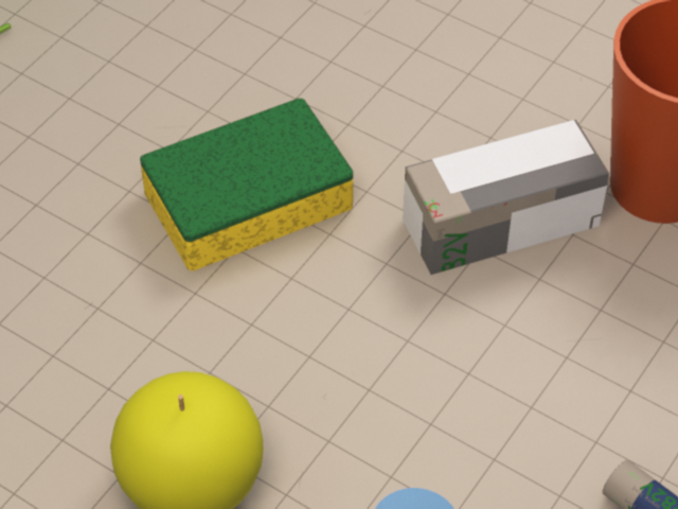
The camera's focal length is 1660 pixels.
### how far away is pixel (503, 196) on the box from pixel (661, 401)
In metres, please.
0.134 m

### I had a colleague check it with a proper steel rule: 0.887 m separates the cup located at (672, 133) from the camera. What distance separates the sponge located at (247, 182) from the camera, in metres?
0.933 m

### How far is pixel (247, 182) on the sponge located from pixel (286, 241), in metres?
0.042 m

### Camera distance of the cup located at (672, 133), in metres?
0.887 m

